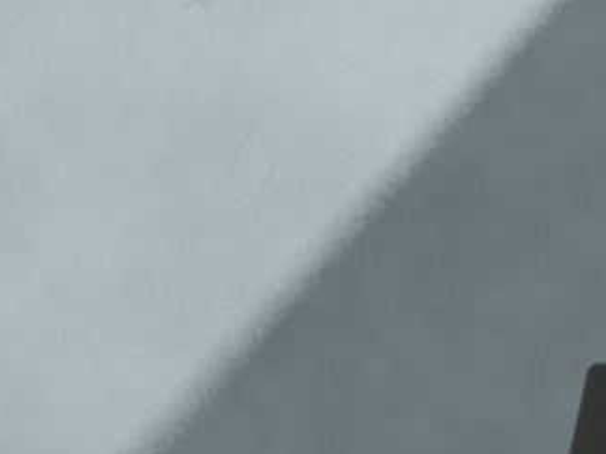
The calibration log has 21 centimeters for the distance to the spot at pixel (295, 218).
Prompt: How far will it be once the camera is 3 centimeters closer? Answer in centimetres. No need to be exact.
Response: 18 centimeters

